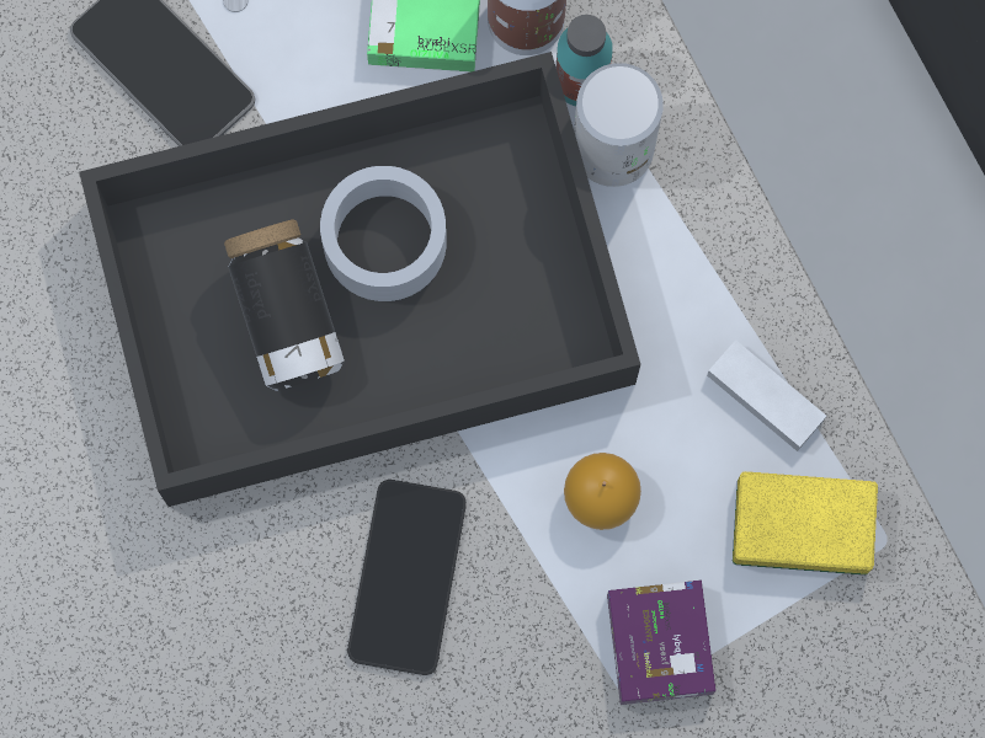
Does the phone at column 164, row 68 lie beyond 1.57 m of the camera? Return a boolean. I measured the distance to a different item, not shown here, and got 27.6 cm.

True.

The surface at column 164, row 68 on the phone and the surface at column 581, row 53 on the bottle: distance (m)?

0.35 m.

